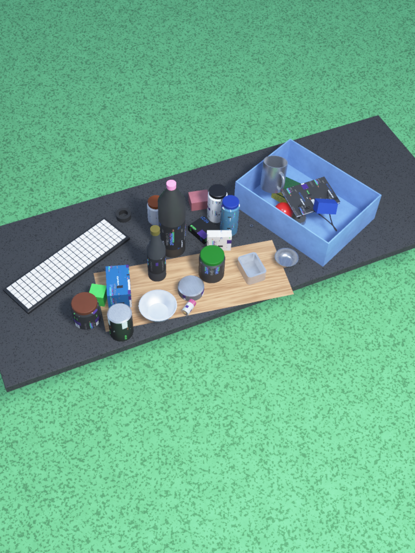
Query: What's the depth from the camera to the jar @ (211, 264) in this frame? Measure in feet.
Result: 7.6 ft
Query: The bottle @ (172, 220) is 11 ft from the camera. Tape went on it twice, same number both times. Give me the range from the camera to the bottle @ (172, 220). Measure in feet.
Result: 11 ft
